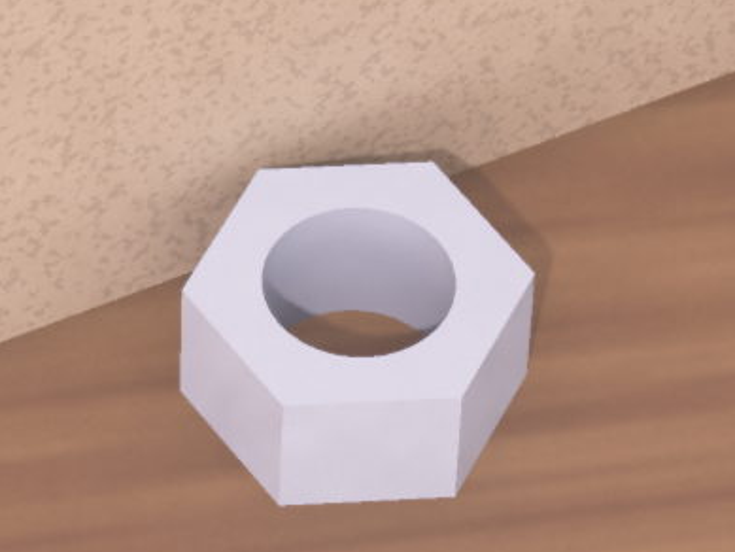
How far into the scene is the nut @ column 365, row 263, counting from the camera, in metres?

0.704

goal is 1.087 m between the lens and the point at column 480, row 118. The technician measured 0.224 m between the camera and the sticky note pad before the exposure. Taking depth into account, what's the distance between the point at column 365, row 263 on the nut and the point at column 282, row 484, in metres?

0.028

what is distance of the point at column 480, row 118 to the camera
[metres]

0.716

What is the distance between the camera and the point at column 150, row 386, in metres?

0.703

